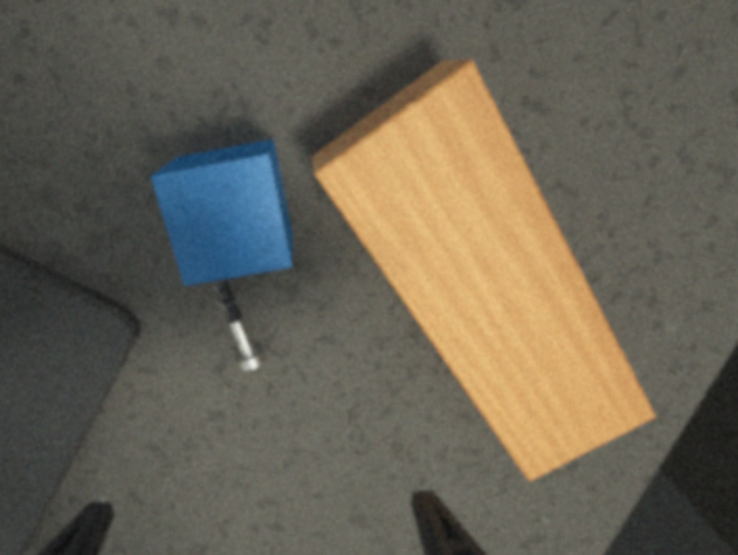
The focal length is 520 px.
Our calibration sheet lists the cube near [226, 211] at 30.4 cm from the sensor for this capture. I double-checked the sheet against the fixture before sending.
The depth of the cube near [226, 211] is 30.4 cm.
